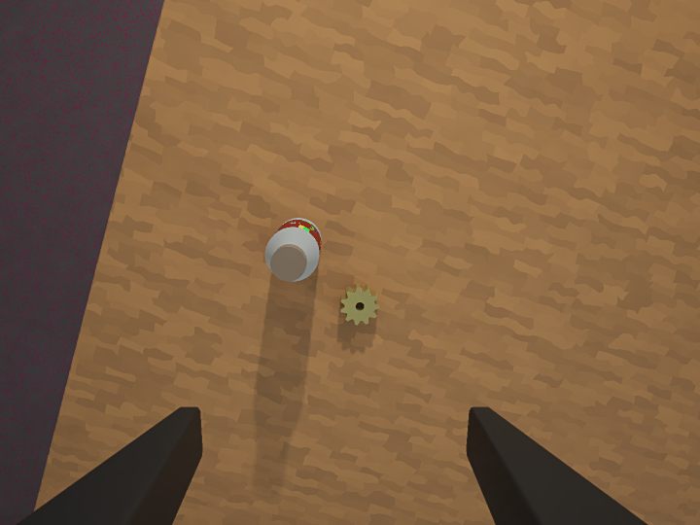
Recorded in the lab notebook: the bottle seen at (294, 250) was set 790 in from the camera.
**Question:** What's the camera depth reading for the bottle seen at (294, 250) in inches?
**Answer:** 790 in can't be right. It looks like about 15 in.

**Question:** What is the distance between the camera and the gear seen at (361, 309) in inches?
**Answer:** 20 in

